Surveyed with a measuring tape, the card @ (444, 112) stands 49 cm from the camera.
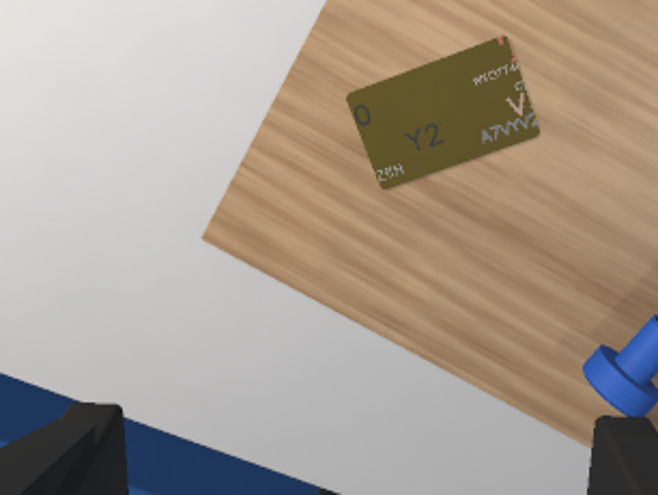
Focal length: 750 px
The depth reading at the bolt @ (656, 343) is 50 cm.
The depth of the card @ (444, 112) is 49 cm.
